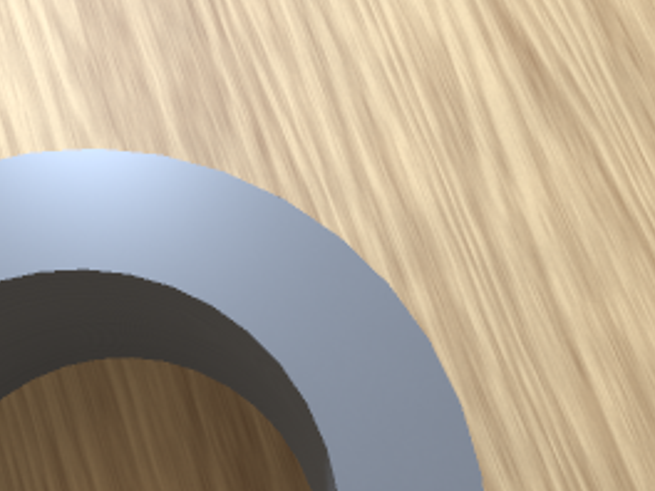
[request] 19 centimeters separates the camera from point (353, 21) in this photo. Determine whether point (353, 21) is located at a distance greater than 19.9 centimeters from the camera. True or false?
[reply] false
